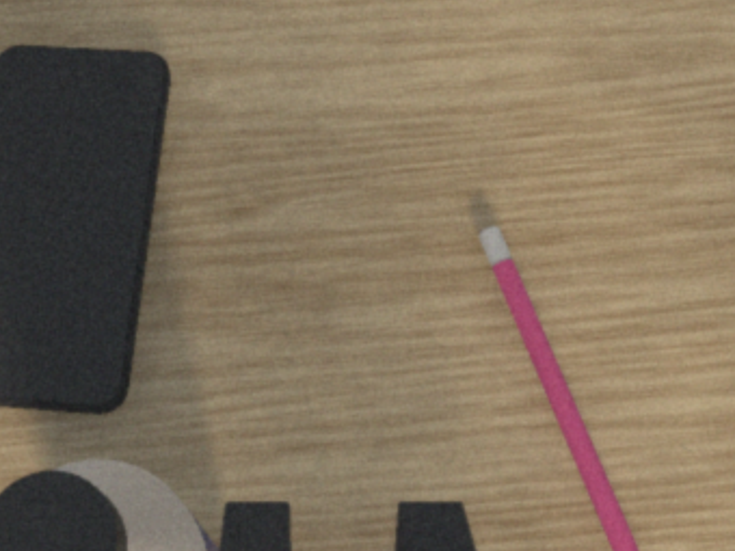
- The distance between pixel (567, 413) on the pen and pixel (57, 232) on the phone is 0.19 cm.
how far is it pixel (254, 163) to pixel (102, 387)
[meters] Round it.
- 0.1 m.
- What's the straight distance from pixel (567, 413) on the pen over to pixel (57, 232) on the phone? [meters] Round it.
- About 0.19 m, going by the photo. Is 0.19 cm a typo?
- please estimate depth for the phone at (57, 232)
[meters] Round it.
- 0.45 m.
